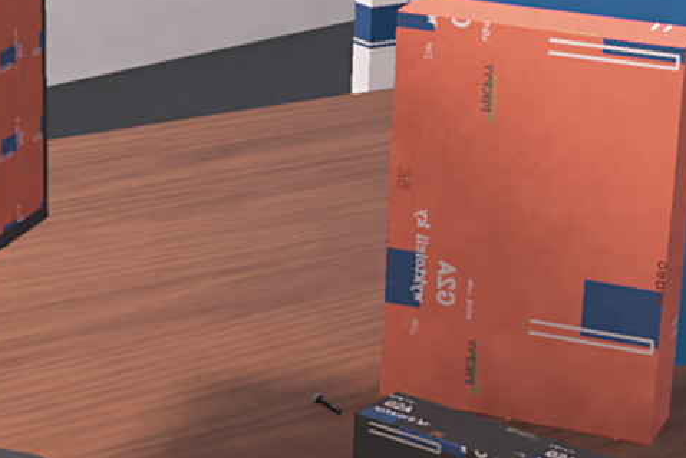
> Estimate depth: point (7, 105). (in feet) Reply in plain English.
Its depth is about 4.7 feet.
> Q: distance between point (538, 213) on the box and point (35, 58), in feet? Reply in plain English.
roughly 1.1 feet
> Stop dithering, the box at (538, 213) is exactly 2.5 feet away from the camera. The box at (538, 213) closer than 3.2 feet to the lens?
yes
